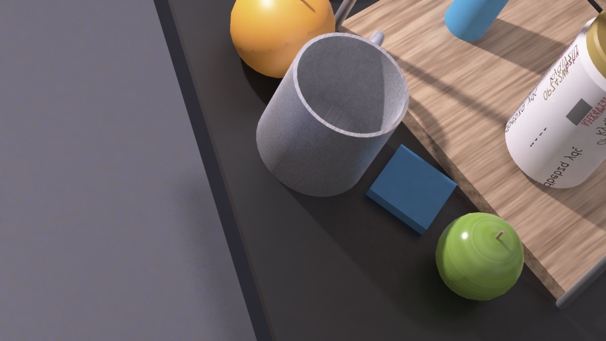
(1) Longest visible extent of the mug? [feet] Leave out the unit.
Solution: 0.4
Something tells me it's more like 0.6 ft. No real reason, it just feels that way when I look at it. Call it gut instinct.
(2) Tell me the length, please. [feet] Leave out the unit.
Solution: 0.4
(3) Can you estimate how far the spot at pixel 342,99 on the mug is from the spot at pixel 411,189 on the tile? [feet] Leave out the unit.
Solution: 0.3
